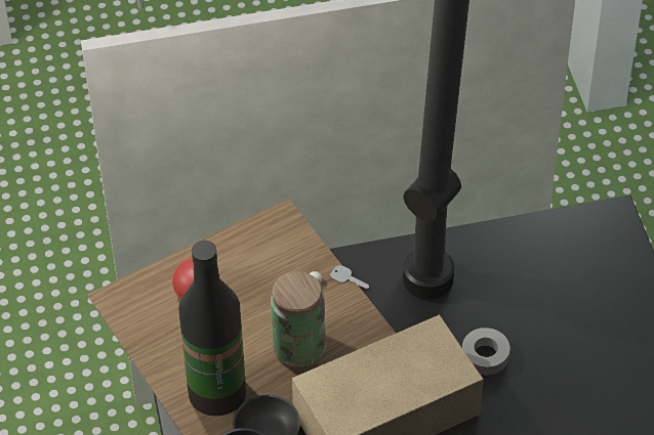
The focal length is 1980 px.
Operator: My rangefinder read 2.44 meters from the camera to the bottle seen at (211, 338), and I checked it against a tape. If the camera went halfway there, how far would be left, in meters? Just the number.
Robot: 1.22
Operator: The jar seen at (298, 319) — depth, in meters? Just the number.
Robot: 2.54
